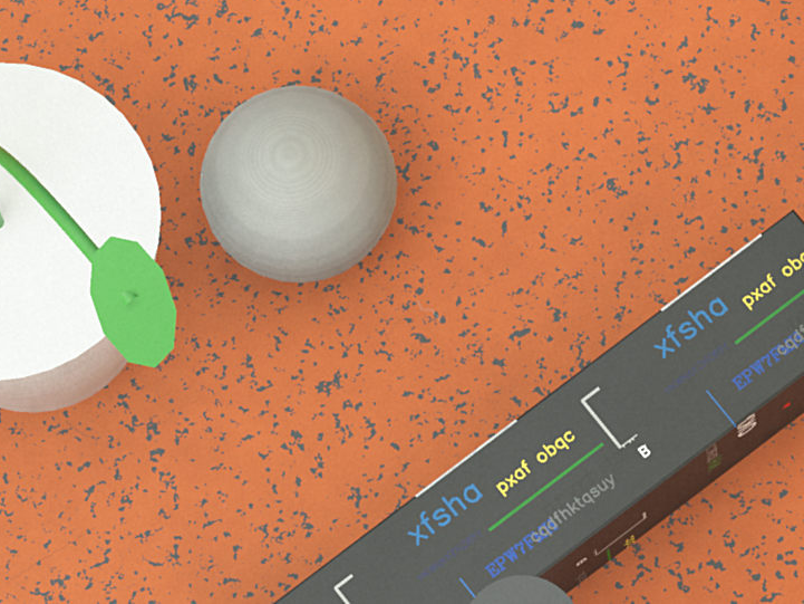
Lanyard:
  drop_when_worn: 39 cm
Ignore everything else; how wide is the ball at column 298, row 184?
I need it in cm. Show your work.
Depth ≈ 178.8 cm
Edge pixels: (211, 140), (386, 228)
Size in pixels = √((386 - 211)² + (228 - 140)²) = 196 px
Focal length ≈ 6250 px
Physical size = depth × size in pixels / focal length = 178.8 × 196 / 6250 = 5.6 cm
